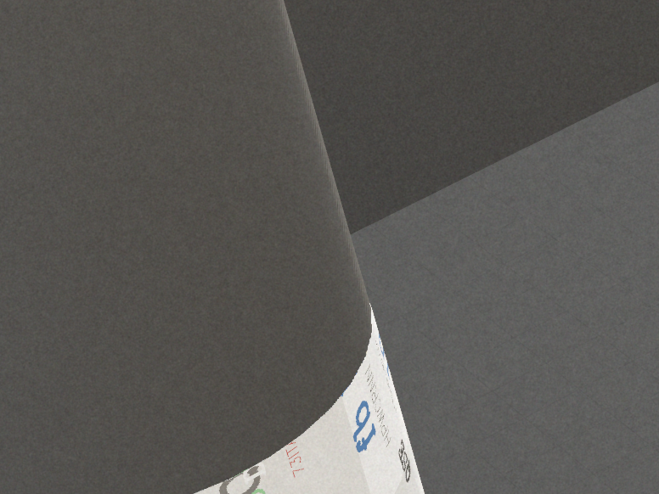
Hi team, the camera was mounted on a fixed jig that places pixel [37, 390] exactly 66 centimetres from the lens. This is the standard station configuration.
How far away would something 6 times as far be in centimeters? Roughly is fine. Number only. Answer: 396
